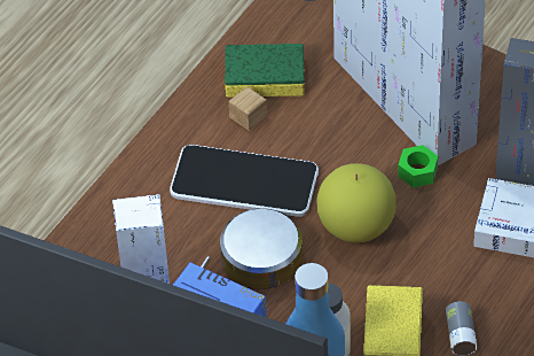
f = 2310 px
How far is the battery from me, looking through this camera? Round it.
around 233 cm
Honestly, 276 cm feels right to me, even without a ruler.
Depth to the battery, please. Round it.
around 233 cm
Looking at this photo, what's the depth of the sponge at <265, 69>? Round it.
around 254 cm
